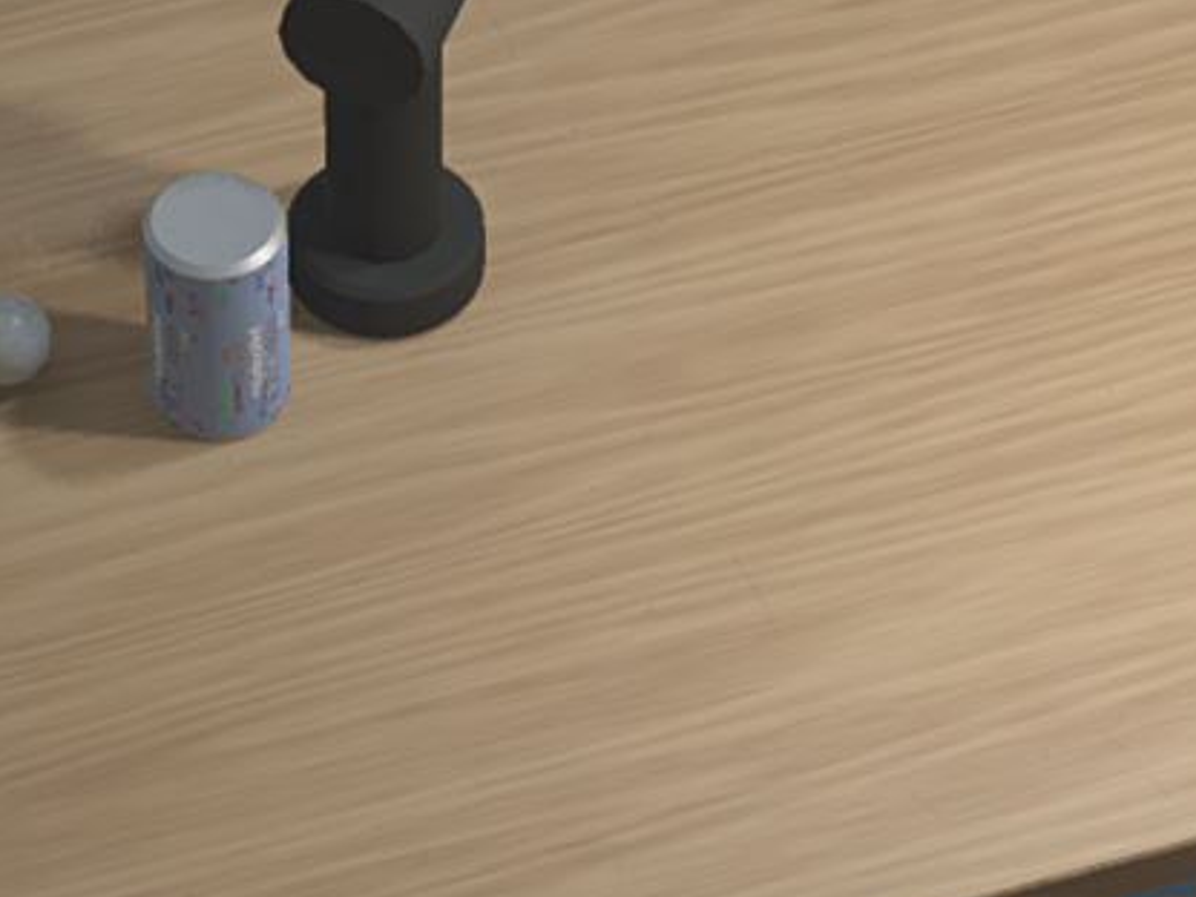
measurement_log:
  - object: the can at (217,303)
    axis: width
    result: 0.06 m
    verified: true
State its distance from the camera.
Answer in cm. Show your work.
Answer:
Actual size = 6.0 cm (as stated)
Edge pixels: (149, 308), (287, 301)
Size in pixels = √((287 - 149)² + (308 - 301)²) = 138 px
Focal length ≈ 7390 px
Distance = focal length × actual size / size in pixels = 7390 × 6.0 / 138 = 321.3 cm
